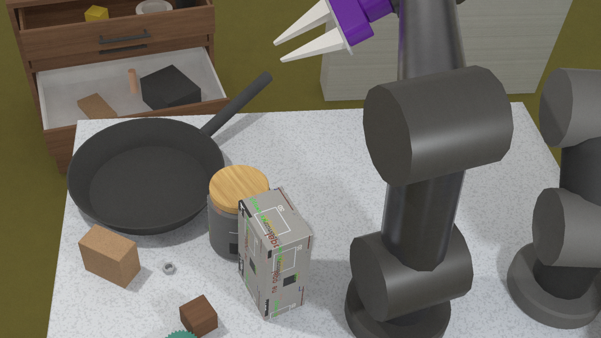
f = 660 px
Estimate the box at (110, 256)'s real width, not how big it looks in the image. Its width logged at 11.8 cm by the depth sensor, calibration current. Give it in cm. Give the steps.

Actual size = 11.8 cm, as given
No estimate is needed, so the answer is 11.8 cm.
